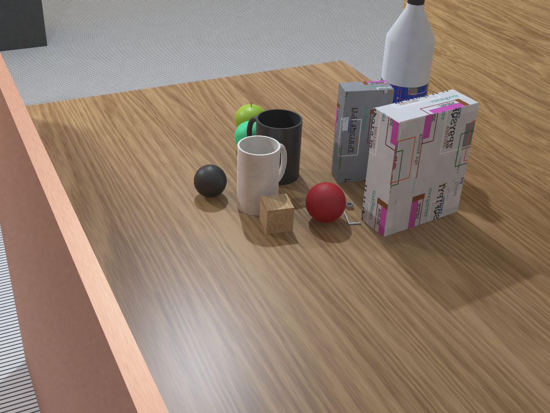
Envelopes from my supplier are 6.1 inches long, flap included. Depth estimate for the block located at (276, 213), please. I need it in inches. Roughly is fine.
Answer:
47 inches.
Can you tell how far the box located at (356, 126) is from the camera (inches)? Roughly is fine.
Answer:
51 inches.
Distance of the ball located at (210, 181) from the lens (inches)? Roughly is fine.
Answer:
49 inches.
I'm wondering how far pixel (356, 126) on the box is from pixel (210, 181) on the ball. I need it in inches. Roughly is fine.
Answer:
11 inches.
